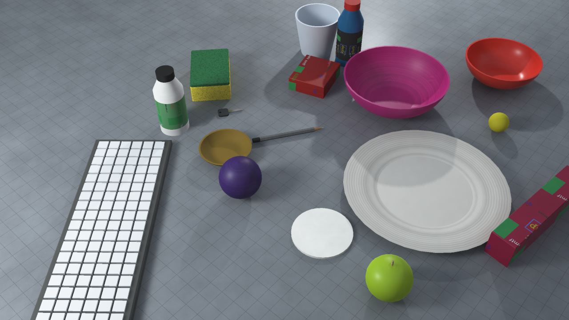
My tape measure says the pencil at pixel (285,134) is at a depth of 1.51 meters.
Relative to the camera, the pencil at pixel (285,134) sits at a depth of 1.51 meters.
